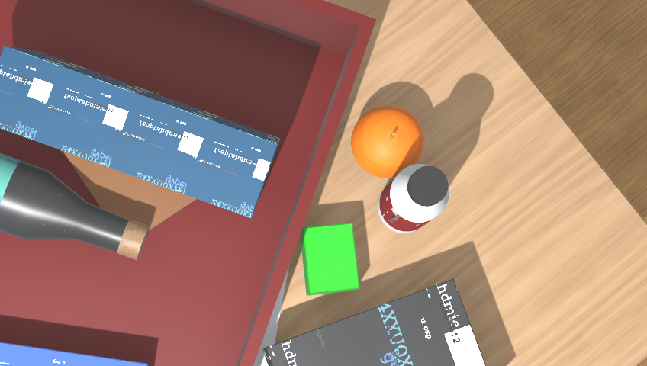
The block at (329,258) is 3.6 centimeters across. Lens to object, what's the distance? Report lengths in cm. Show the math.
Physical size = 3.6 cm (your figure)
Edges: (302, 261), (356, 256)
Size in the image = √((356 - 302)² + (261 - 256)²) = 54 px
Focal length ≈ 1580 px
Distance from the camera = focal length · physical size / size in the image = 1580 · 3.6 / 54 = 105.3 cm
